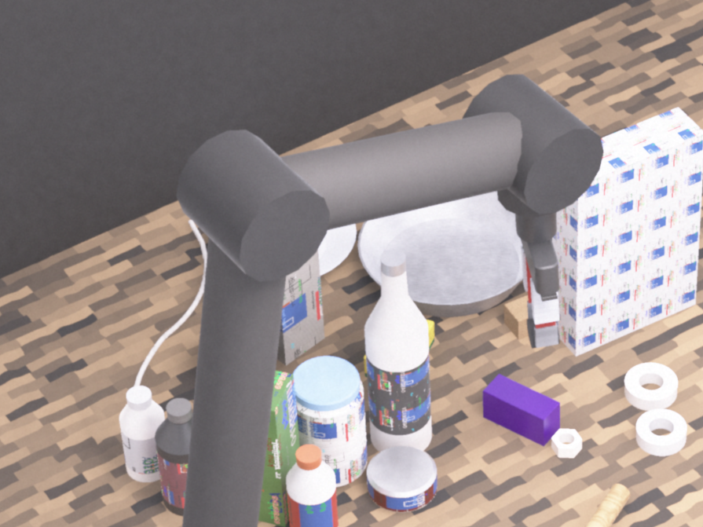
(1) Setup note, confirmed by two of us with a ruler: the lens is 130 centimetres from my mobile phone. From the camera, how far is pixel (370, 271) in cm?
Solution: 357 centimetres
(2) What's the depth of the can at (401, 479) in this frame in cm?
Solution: 331 centimetres
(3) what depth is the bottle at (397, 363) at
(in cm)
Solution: 327 centimetres
